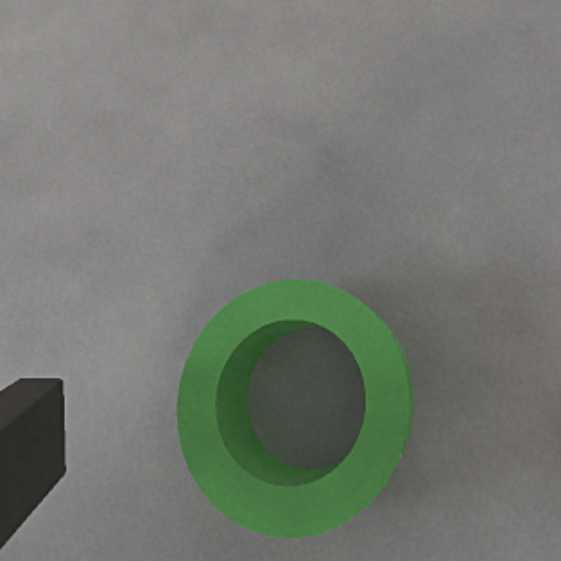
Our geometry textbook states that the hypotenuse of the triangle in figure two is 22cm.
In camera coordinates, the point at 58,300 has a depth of 15.5cm.
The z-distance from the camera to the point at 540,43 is 12.5cm.
